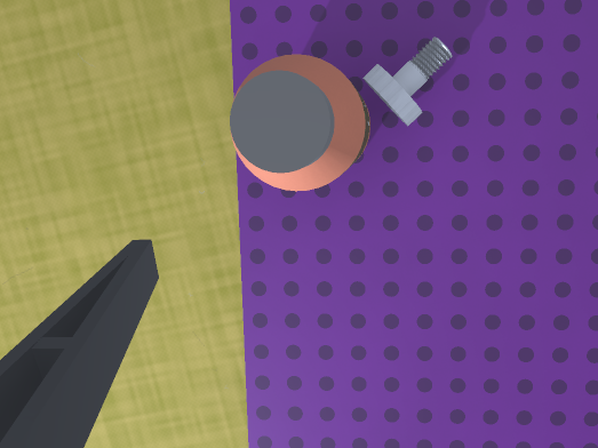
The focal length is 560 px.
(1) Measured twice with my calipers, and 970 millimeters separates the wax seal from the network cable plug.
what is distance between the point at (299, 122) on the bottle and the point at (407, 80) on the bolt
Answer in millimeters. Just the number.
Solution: 88
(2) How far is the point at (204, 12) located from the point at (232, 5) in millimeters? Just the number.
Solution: 14
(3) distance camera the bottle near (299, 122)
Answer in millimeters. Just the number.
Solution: 164
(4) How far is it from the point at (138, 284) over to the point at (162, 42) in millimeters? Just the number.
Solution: 201
